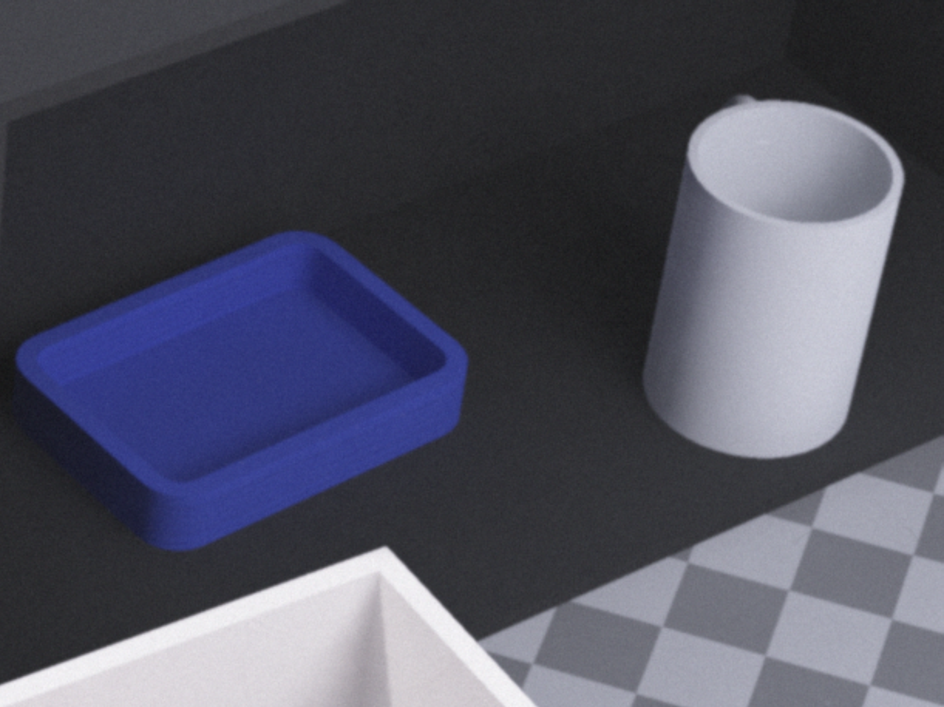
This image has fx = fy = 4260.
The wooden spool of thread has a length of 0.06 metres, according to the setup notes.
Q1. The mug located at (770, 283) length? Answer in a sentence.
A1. The span of the mug located at (770, 283) along its longest direction is 0.11 metres.

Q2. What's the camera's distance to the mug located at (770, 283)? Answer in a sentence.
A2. The z-distance from the camera to the mug located at (770, 283) is 1.33 metres.

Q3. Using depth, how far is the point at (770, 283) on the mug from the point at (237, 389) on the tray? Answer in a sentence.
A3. As the crow flies, the point at (770, 283) on the mug to the point at (237, 389) on the tray is 0.17 metres.

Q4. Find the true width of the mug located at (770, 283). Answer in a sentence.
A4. In reality, the mug located at (770, 283) is 0.07 metres wide.

